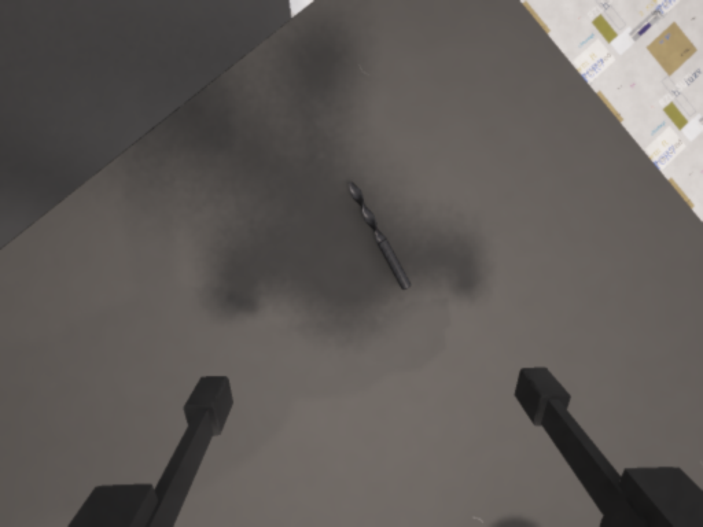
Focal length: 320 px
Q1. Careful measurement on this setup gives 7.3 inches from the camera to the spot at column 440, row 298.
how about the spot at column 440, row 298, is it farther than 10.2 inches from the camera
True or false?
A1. false

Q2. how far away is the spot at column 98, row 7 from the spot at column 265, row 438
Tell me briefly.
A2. Straight line: 14.9 inches.

